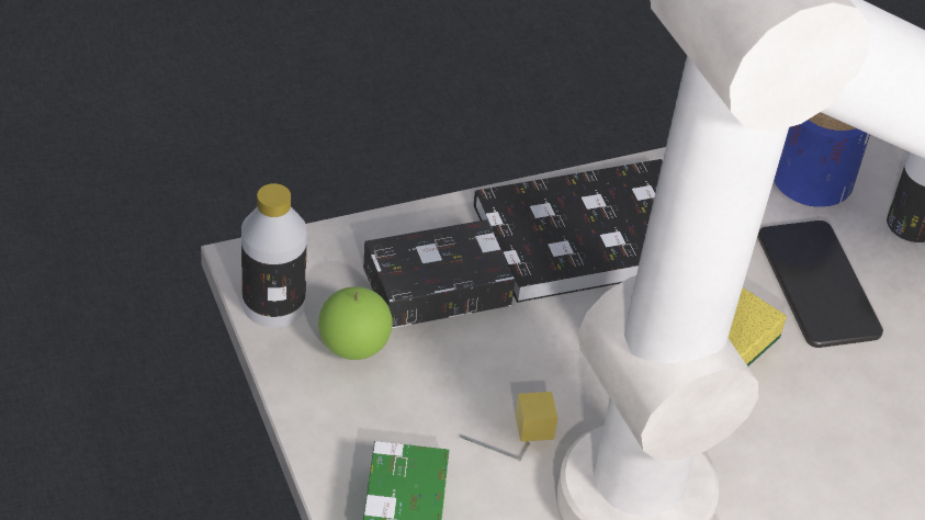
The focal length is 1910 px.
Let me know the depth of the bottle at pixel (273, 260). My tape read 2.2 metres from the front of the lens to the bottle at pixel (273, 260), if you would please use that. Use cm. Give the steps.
Depth: about 220.0 cm, as given
There's nothing to calculate: the depth is 220.0 cm.
